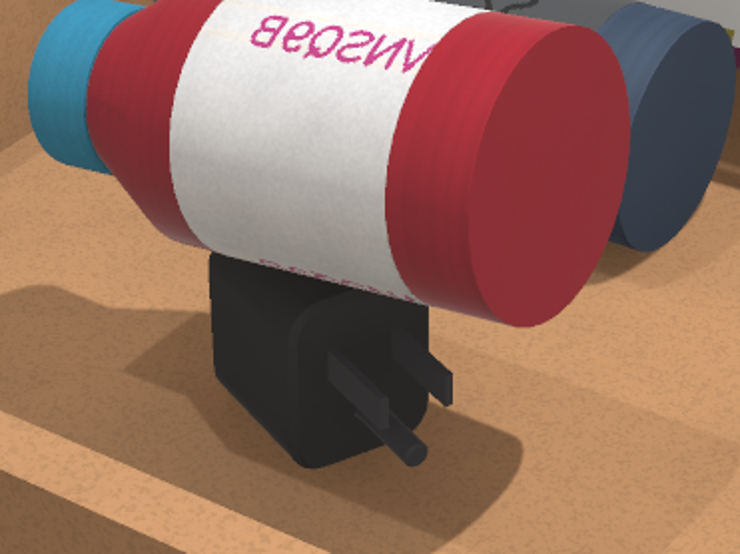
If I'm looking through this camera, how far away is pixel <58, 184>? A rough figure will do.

0.5 m

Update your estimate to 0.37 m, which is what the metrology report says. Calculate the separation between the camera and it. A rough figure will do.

0.37 m

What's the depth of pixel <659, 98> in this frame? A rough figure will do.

0.33 m

